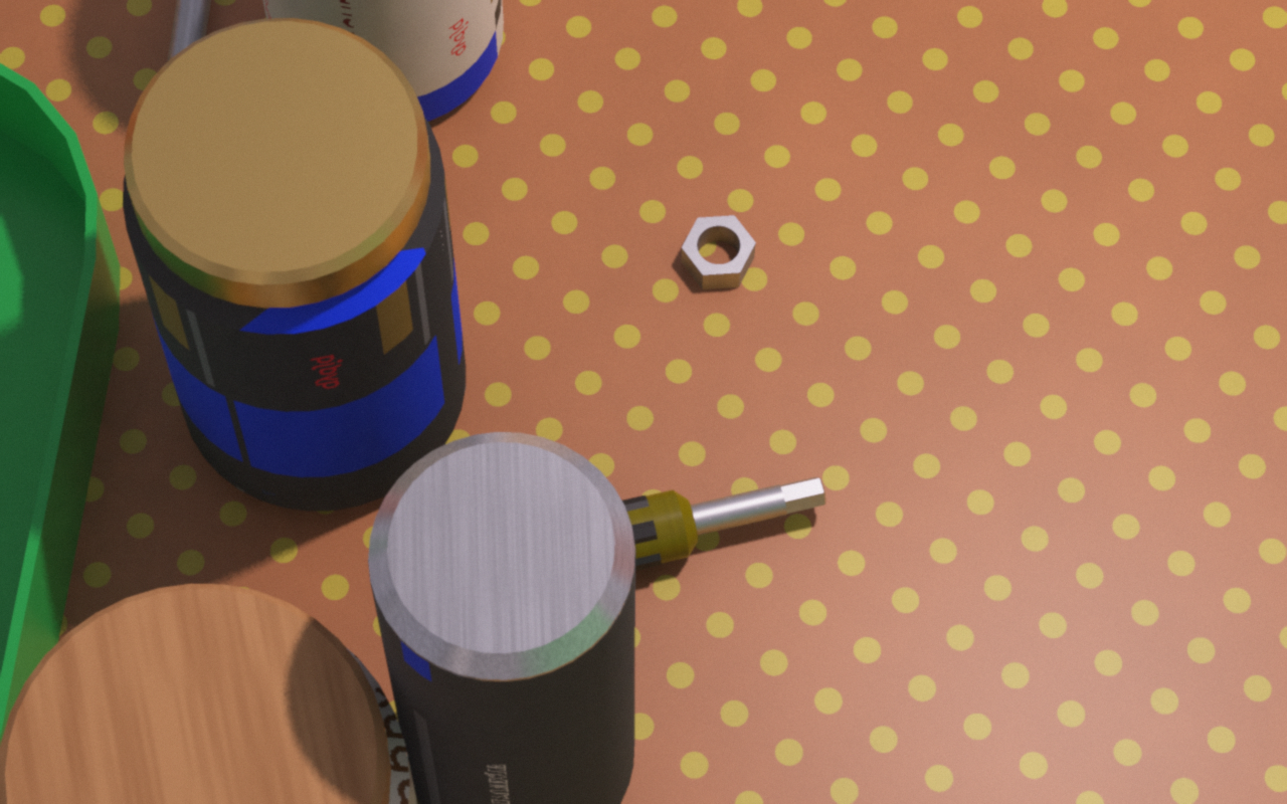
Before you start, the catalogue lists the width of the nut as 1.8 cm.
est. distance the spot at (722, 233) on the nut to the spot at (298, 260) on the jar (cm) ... 16.4
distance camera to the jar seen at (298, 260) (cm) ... 66.6
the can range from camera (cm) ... 62.4
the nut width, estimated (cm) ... 1.8
